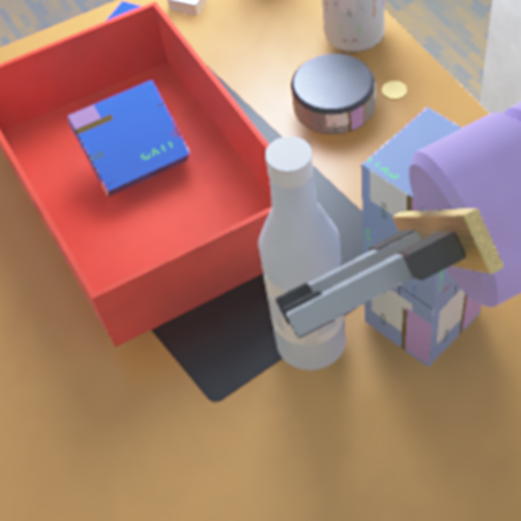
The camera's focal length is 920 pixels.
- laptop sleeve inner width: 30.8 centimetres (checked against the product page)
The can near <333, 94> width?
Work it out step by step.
Depth ≈ 90.3 cm
Opposite edges: (292, 93), (375, 93)
Size in pixels = 375 - 292 = 83 px
Physical size = depth · size in pixels / focal length = 90.3 · 83 / 920 = 8.1 cm
